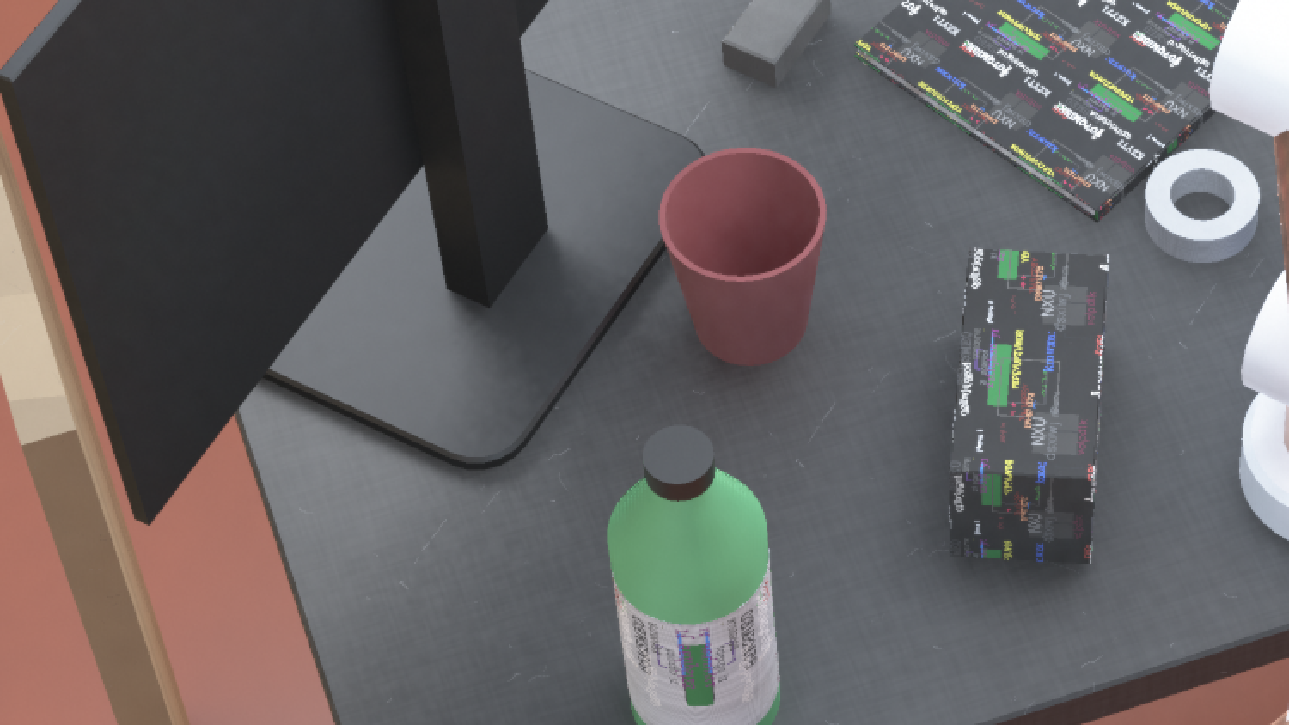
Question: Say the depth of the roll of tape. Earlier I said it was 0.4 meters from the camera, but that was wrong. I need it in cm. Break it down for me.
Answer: True span ≈ 5.5 cm
Edges: (1145, 206), (1257, 206)
Apparent span = 1257 - 1145 = 112 px
Focal length ≈ 4160 px
Distance from the camera = focal length * true span / apparent span = 4160 * 5.5 / 112 = 204.3 cm
